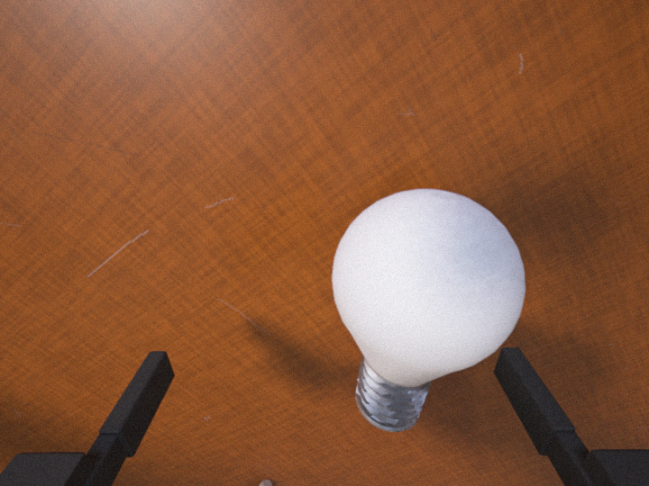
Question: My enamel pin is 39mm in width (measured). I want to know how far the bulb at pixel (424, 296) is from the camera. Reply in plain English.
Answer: Relative to the camera, the bulb at pixel (424, 296) sits at a depth of 71mm.

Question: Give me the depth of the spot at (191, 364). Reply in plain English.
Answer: The camera is separated from the spot at (191, 364) by 157mm.

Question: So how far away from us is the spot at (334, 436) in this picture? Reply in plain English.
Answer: The spot at (334, 436) sits 180mm from the camera.

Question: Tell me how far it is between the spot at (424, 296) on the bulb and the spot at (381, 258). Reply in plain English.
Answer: A straight line from the spot at (424, 296) on the bulb to the spot at (381, 258) would be 13mm long.

